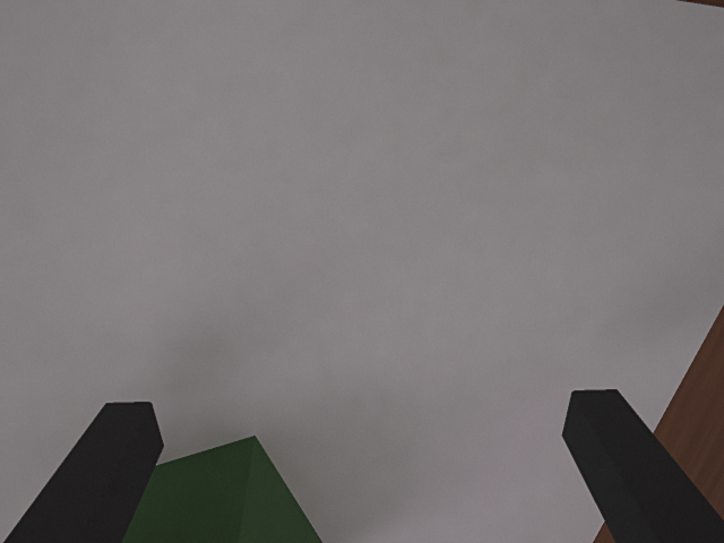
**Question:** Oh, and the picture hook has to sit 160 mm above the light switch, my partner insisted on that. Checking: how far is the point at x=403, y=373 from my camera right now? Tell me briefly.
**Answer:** Around 99 mm.

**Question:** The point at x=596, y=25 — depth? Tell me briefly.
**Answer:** Looks like 70 mm.

